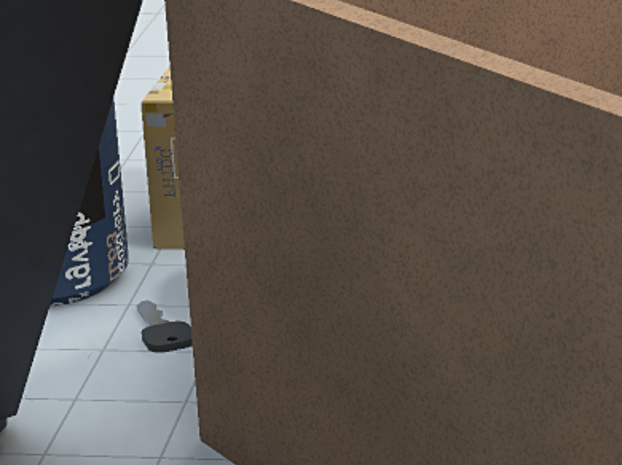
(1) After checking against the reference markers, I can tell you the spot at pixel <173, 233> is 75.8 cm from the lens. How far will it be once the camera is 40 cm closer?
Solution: 35.8 cm
